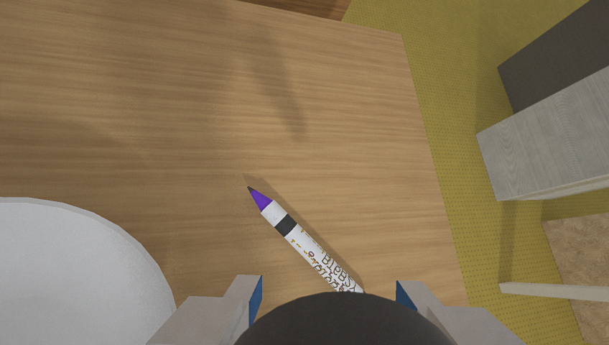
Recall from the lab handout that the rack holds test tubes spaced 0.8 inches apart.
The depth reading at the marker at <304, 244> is 8.3 inches.
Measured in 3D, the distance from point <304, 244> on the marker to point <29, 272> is 6.9 inches.
